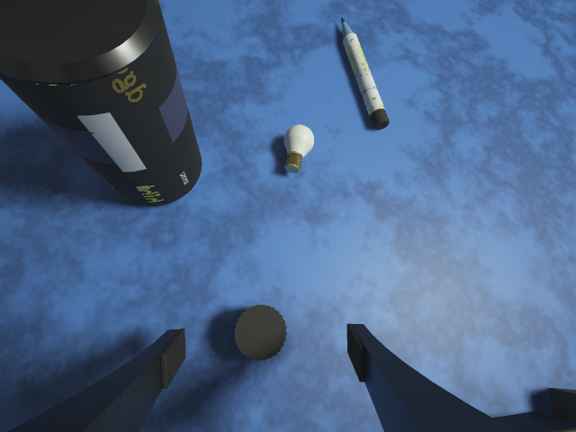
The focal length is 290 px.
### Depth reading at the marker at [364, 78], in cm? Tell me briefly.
About 25.9 cm.

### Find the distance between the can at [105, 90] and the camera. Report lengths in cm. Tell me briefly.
Roughly 10.6 cm from the viewpoint.

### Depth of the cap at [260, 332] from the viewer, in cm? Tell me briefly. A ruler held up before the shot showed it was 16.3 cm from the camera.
No need to estimate: it's 16.3 cm.

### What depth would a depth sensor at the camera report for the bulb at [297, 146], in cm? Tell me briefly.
It's 21.8 cm away.

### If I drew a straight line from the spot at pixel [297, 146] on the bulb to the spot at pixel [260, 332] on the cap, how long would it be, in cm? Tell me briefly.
Straight line: 13.2 cm.

